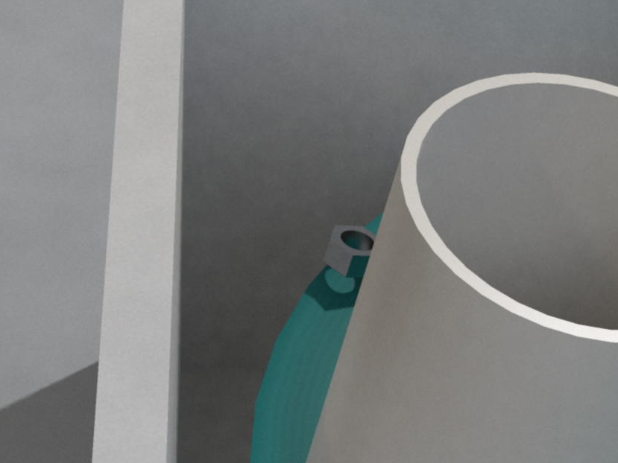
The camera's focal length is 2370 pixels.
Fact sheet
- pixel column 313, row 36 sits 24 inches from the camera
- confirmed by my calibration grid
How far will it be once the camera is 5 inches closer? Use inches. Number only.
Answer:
19
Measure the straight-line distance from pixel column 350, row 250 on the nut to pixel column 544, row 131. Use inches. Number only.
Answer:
3.7
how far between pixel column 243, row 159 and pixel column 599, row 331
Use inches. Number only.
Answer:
8.9
